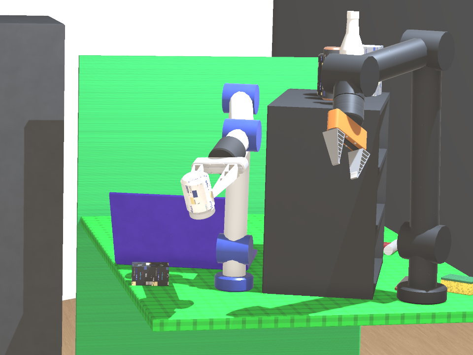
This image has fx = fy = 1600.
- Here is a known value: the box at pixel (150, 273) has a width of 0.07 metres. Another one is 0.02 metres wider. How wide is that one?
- It works out to 0.09 metres.
